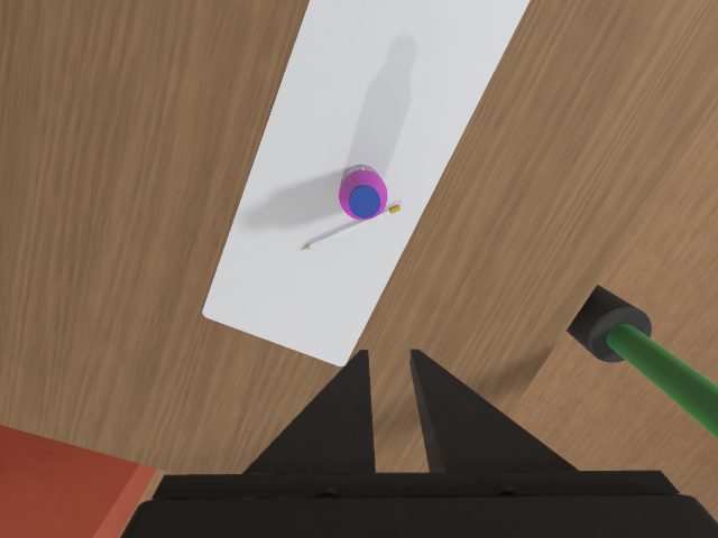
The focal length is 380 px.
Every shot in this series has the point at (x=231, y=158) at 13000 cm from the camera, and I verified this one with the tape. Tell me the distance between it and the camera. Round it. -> That 13000 cm doesn't fit this picture. I'd estimate 46 cm.
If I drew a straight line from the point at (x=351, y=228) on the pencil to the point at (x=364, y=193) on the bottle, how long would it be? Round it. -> 14 cm
